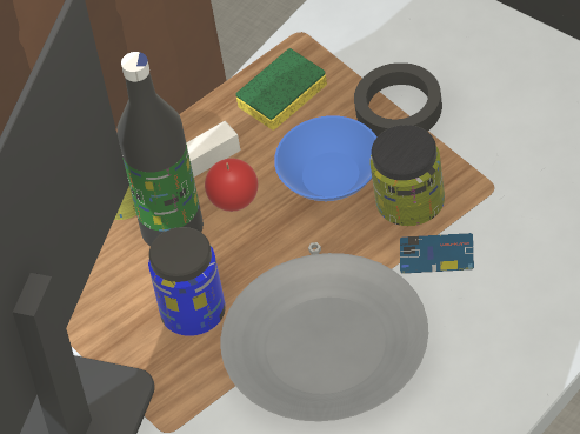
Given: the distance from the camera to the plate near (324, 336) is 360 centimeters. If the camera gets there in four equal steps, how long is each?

That comes to 90 centimeters.

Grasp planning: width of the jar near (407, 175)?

8 centimeters wide.

